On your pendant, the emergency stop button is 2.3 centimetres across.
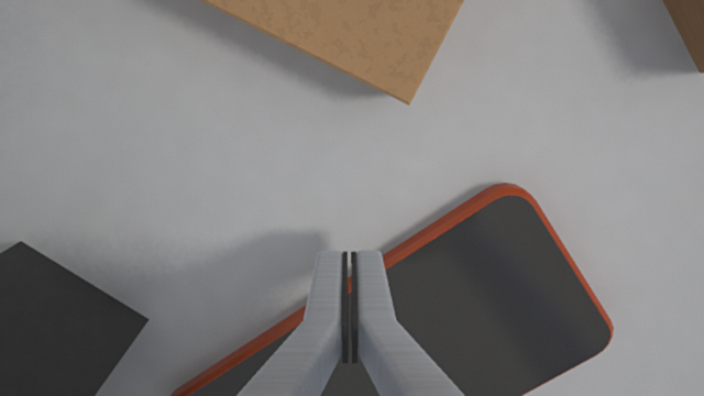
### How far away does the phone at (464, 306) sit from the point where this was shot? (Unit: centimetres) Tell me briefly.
That's 15.1 cm.

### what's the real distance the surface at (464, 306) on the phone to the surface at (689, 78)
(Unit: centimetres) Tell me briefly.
9.7 cm or so.

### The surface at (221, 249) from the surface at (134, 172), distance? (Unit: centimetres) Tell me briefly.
Roughly 3.7 cm in a straight line.

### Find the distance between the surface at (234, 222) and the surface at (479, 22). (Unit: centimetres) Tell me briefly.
My estimate is 9.7 cm.

